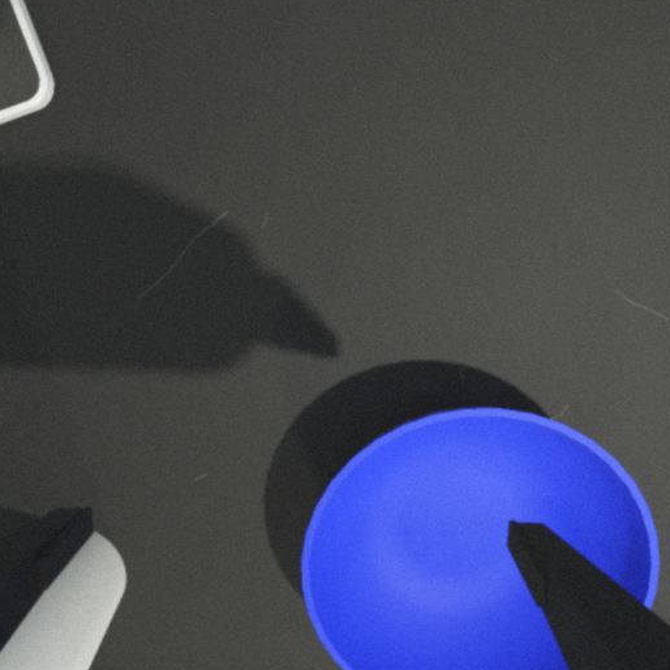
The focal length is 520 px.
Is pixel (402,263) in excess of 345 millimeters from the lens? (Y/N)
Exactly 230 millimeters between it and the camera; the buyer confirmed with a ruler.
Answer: N
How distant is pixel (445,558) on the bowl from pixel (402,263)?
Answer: ~145 millimeters
